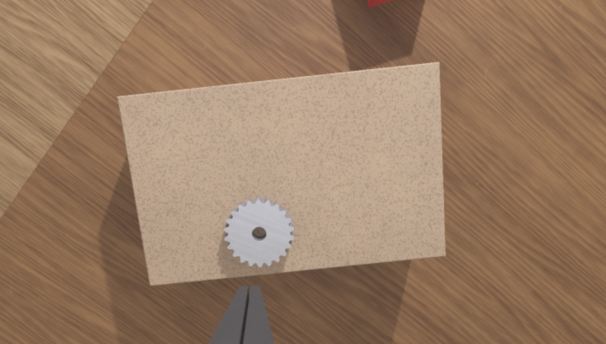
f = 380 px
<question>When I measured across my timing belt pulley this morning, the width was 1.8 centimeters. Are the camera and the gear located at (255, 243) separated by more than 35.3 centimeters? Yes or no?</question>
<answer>No</answer>
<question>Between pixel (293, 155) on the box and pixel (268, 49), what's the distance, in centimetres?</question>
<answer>roughly 9.4 centimeters</answer>
